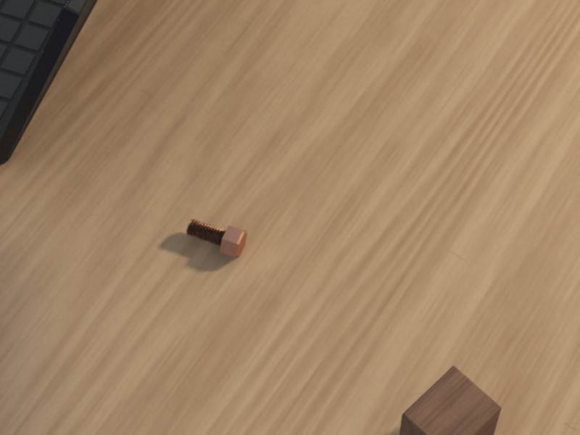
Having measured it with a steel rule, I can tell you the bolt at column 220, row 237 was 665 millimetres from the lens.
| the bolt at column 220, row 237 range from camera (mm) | 665 |
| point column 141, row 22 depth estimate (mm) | 740 |
